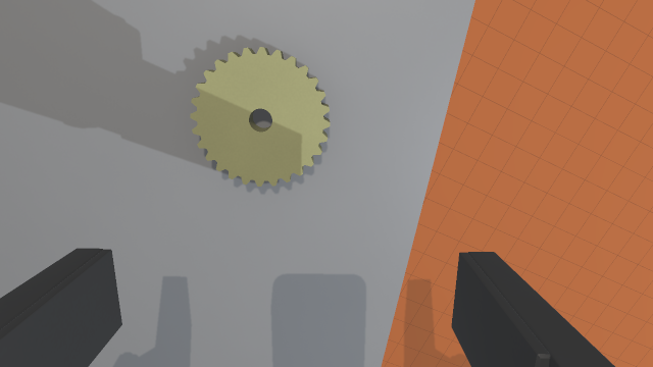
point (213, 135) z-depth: 6.1 in
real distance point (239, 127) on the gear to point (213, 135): 0.4 in
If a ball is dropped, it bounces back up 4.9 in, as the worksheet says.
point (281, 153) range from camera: 6.2 in
